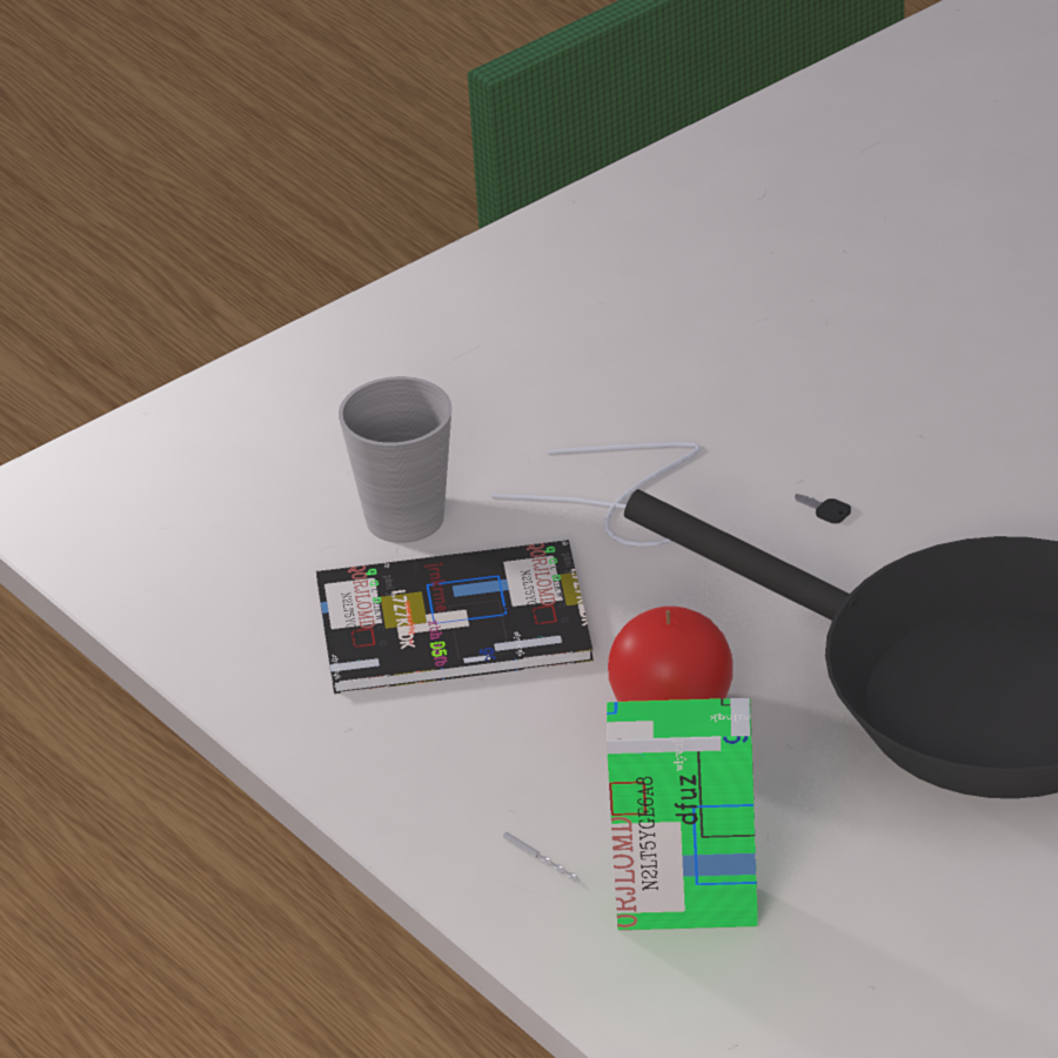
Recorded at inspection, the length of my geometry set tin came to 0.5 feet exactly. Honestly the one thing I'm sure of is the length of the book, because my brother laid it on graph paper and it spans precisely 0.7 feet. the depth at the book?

The camera is 12.9 feet from the book.

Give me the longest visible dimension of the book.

The answer is 0.7 feet.

